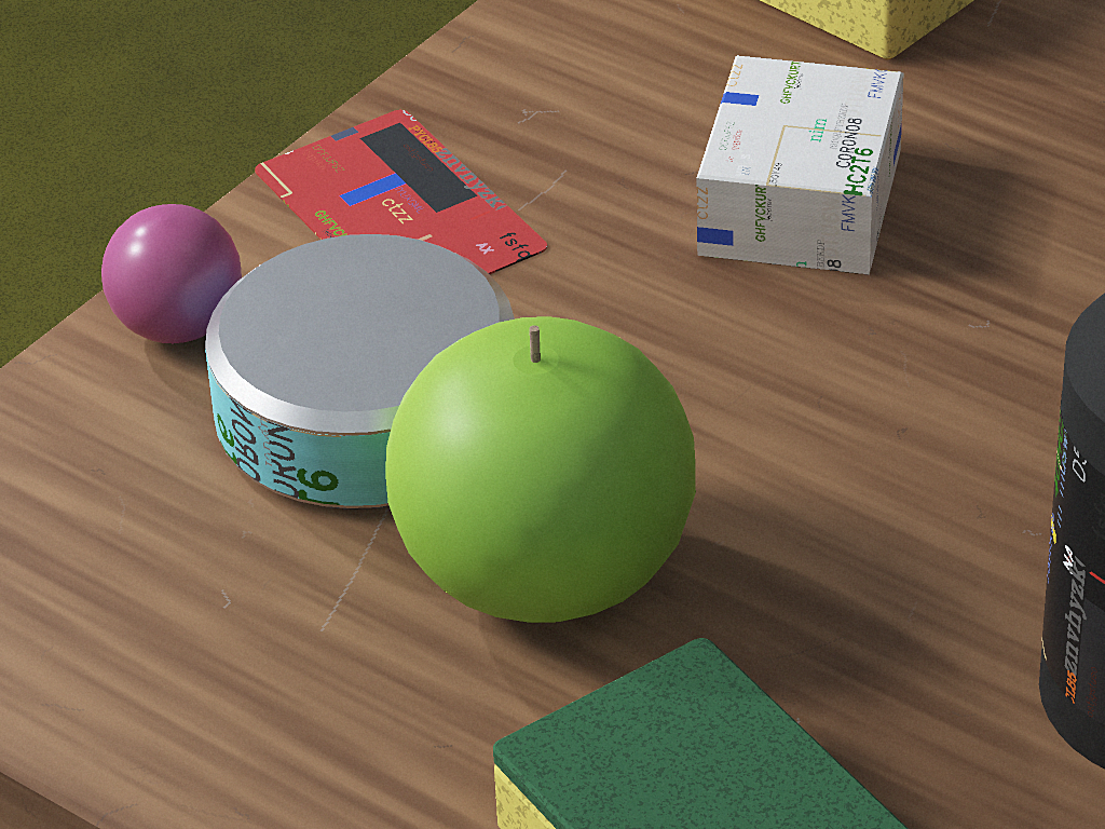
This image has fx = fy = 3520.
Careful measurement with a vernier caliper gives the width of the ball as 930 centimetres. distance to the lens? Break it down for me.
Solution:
930 centimetres can't be right, so I'll go by the picture.
True span ≈ 3.6 cm
Edges: (112, 236), (218, 303)
Apparent span = √((218 − 112)² + (303 − 236)²) = 125 px
Distance from the camera = focal length × true span / apparent span = 3520 × 3.6 / 125 = 101.4 cm
